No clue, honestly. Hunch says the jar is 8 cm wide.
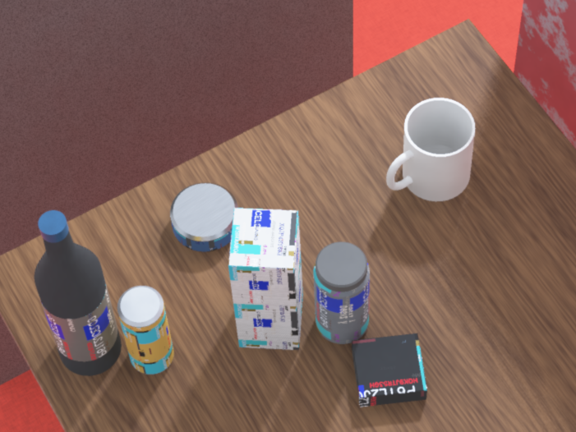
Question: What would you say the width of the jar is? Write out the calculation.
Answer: Depth ≈ 193.5 cm
Edges: (315, 292), (369, 292)
Size in the image = 369 - 315 = 54 px
Focal length ≈ 1690 px
Real size = depth * size in the image / focal length = 193.5 * 54 / 1690 = 6.2 cm
